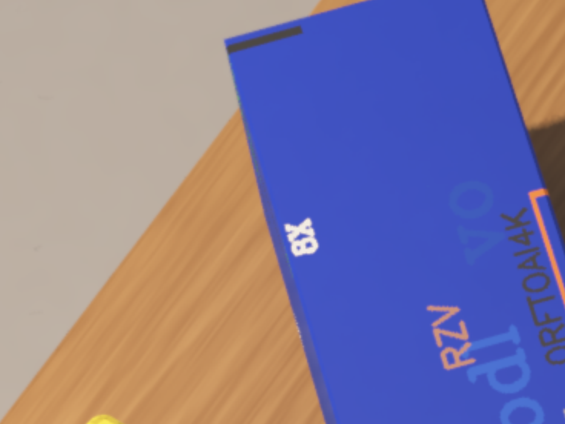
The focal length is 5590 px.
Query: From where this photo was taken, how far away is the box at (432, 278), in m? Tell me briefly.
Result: The depth of the box at (432, 278) is 1.21 m.
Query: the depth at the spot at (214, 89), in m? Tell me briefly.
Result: The spot at (214, 89) has a depth from the camera of 2.38 m.
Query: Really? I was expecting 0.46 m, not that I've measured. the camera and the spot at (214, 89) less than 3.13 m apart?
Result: yes
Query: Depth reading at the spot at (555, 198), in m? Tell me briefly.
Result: The spot at (555, 198) sits 1.31 m from the camera.
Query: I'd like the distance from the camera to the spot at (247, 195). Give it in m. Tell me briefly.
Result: In camera coordinates, the spot at (247, 195) has a depth of 1.32 m.
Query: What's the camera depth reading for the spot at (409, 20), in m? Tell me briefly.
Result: The camera is separated from the spot at (409, 20) by 1.24 m.
